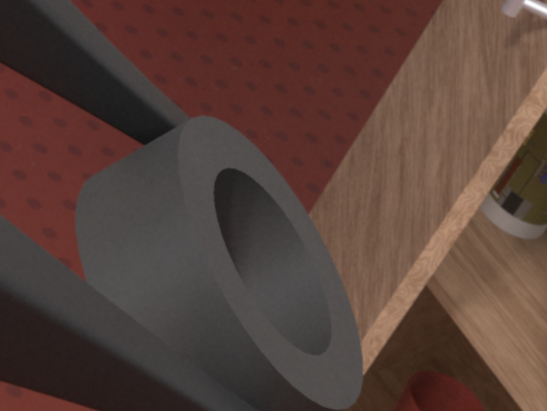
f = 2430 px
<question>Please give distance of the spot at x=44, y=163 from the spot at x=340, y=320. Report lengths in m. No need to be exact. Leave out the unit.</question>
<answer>1.75</answer>
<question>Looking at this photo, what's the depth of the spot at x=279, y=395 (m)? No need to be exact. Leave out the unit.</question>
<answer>0.36</answer>
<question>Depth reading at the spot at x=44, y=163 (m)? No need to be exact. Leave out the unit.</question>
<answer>2.12</answer>
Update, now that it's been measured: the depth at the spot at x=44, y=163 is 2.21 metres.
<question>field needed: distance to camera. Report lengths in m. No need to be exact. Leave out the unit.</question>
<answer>2.21</answer>
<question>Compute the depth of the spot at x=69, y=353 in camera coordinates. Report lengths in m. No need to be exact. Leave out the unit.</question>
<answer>0.32</answer>
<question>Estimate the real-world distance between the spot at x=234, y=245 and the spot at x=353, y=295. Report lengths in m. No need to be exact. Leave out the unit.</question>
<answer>1.32</answer>
